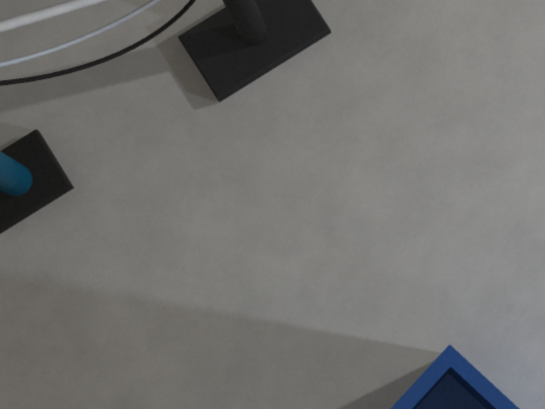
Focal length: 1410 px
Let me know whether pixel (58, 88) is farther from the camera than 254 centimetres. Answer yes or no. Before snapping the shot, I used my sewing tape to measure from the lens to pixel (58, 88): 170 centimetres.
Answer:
no
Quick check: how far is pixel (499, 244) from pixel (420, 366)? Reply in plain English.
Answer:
I get 17 centimetres.
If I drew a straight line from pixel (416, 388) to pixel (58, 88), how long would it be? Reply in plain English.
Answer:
Straight line: 59 centimetres.
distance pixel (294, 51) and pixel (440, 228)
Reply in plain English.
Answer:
27 centimetres
